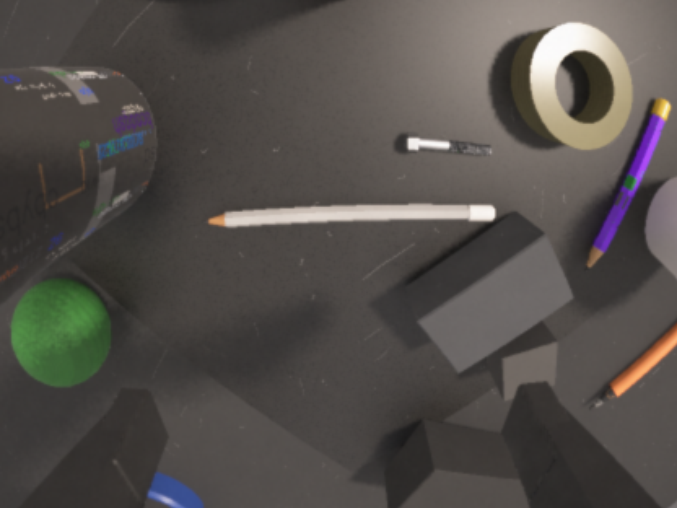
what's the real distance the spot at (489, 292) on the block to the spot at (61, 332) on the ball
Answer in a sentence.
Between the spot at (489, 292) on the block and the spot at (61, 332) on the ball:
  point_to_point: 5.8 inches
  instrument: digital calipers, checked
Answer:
From the spot at (489, 292) on the block to the spot at (61, 332) on the ball it is 5.8 inches.
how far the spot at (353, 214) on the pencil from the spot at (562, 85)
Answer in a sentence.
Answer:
A string stretched from the spot at (353, 214) on the pencil to the spot at (562, 85) would measure 3.5 inches.
